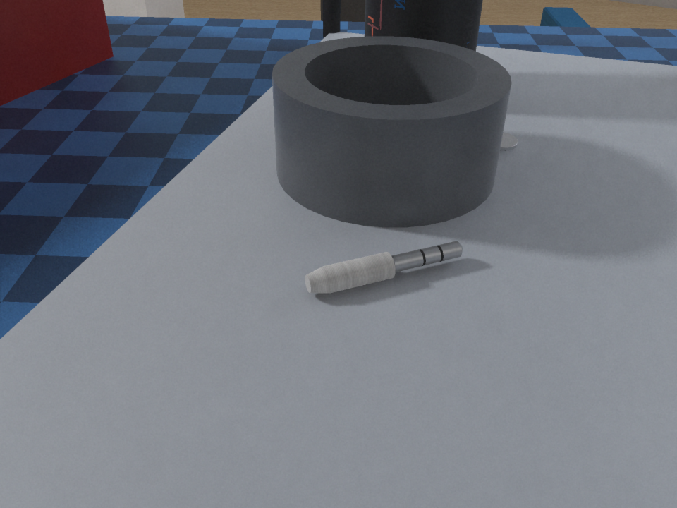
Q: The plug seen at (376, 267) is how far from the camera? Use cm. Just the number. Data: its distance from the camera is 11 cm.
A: 11
